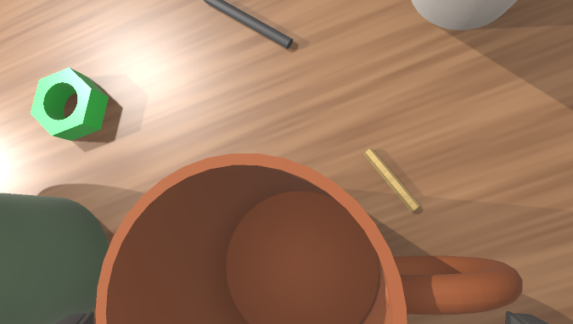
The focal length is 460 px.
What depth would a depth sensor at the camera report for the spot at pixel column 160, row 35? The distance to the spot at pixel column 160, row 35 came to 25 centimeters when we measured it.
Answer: 25 centimeters.
